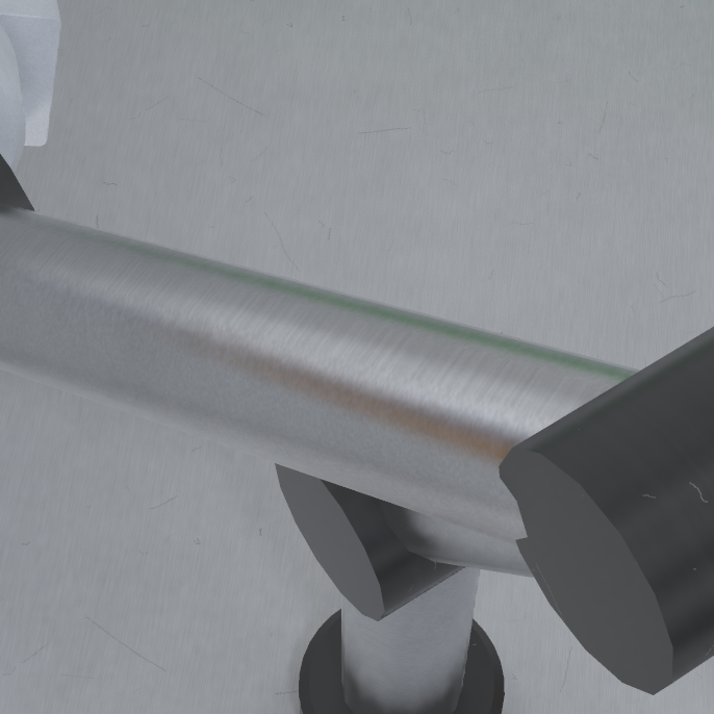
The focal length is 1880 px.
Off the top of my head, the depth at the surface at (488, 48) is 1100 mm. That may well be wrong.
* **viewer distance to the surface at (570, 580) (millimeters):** 394
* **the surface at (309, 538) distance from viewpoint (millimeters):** 573
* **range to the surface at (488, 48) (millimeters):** 901
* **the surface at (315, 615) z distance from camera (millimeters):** 746
